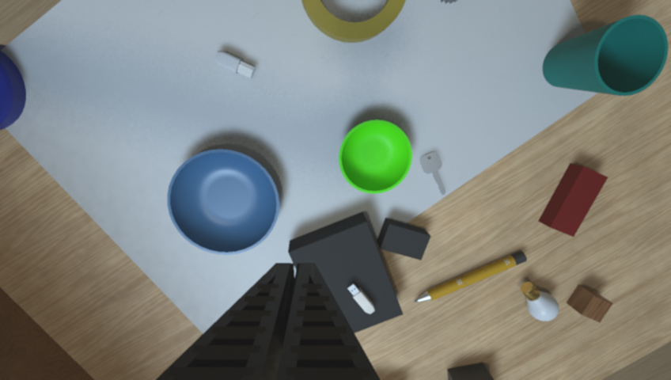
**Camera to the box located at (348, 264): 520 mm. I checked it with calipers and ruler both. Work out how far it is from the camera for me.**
520 mm

